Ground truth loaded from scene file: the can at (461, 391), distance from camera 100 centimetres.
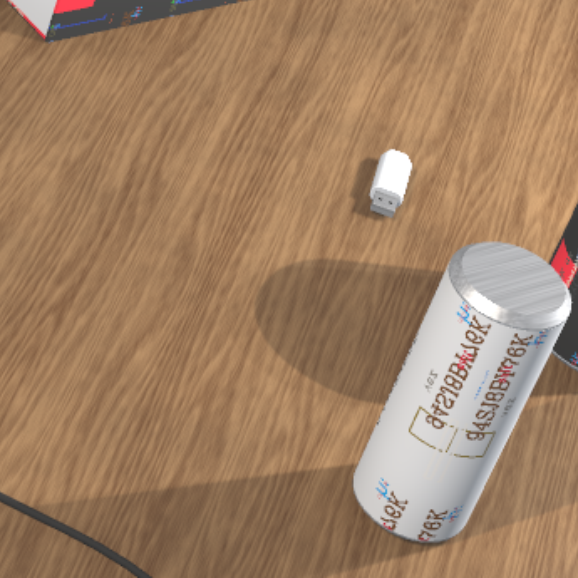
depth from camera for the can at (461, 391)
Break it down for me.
Distance = 100.0 cm (from the question)
So the depth is 100.0 cm.
